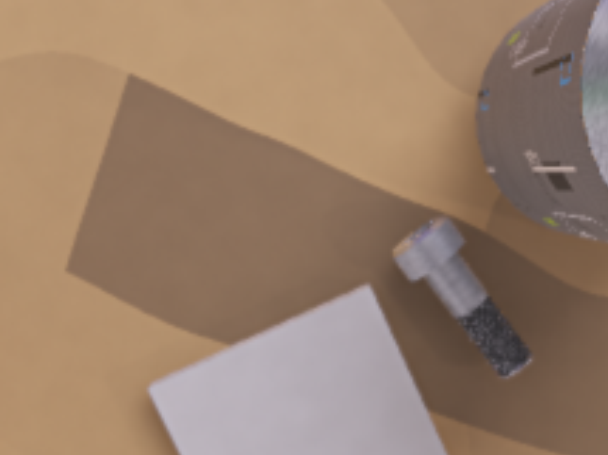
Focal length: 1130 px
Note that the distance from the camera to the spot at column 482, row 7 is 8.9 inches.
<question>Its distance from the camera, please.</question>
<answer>8.9 inches.</answer>
